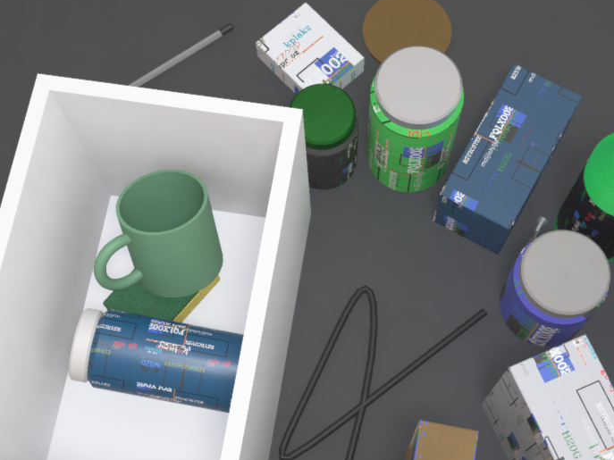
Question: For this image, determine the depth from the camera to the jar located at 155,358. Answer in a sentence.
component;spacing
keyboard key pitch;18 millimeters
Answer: That's 828 millimeters.

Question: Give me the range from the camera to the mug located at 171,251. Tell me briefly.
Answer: Around 831 millimeters.

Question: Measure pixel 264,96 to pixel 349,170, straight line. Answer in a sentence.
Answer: That's roughly 123 millimeters.

